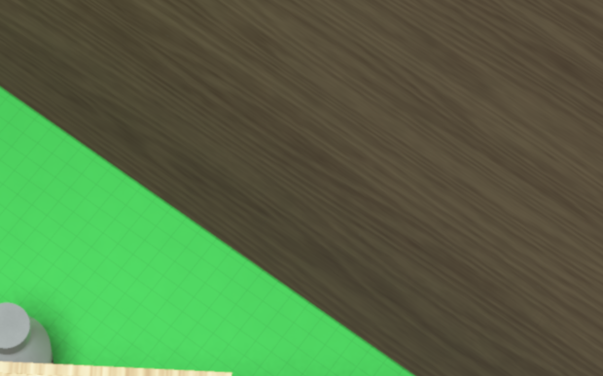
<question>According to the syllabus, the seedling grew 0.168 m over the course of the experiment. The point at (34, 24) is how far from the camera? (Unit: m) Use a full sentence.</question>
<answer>Measured from the camera, the point at (34, 24) is 2.31 m away.</answer>
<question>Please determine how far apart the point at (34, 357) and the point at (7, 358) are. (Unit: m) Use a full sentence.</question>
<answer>The vector from the point at (34, 357) to the point at (7, 358) has a length of 0.02 m.</answer>
